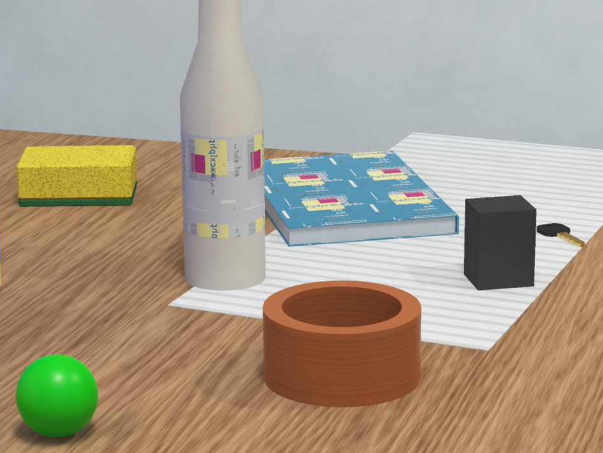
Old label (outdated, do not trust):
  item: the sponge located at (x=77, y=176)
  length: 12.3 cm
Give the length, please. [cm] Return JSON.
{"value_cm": 10}
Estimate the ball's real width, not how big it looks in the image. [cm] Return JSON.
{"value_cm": 4.8}
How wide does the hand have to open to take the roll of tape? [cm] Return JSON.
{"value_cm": 9.8}
